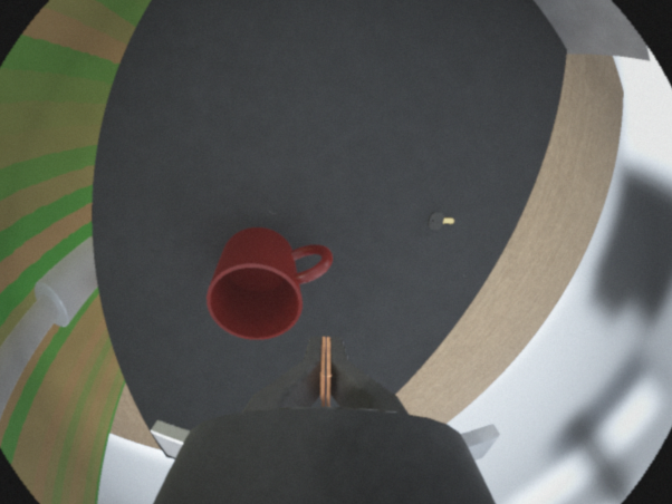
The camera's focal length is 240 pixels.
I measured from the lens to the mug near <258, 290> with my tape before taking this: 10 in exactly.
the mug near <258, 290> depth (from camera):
10 in
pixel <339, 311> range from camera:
12 in
